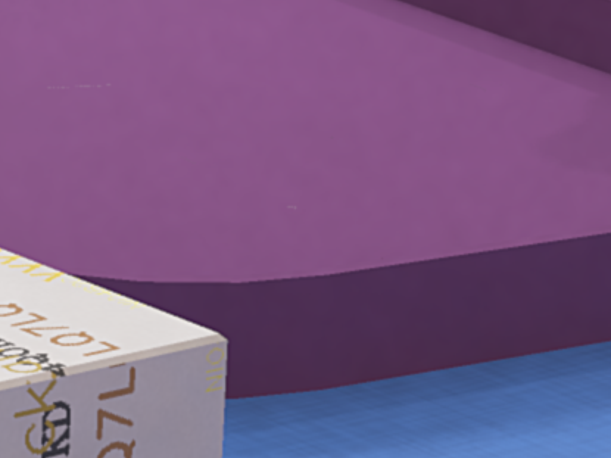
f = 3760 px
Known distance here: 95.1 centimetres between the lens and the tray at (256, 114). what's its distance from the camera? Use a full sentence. Along the camera's viewing axis, the tray at (256, 114) is 95.1 centimetres out.
